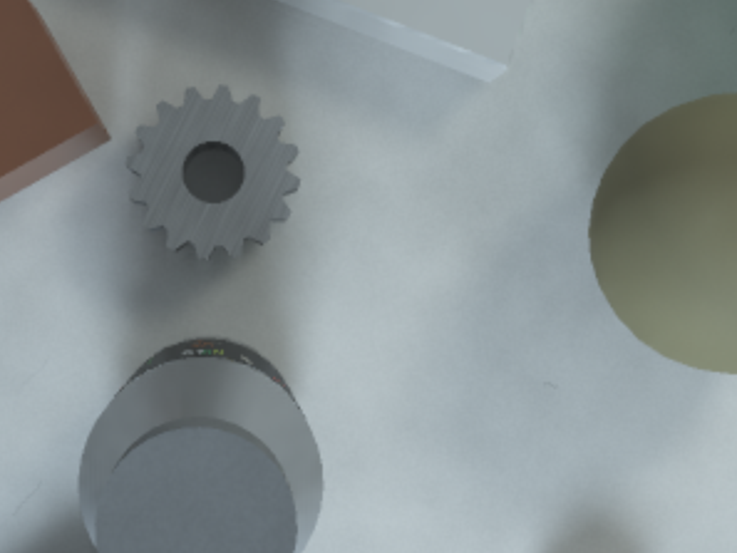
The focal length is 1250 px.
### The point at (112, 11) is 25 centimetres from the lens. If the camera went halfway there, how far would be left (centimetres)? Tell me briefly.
That would be 12.5 centimetres.

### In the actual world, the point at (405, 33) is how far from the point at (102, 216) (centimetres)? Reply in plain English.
Straight-line distance, the point at (405, 33) to the point at (102, 216): 7.1 centimetres.

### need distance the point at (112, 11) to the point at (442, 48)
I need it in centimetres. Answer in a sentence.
Between the point at (112, 11) and the point at (442, 48), the distance is 6.7 centimetres.

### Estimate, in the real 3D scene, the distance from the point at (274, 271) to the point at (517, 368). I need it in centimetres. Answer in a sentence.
The segment joining the point at (274, 271) and the point at (517, 368) has a length of 5.4 centimetres.

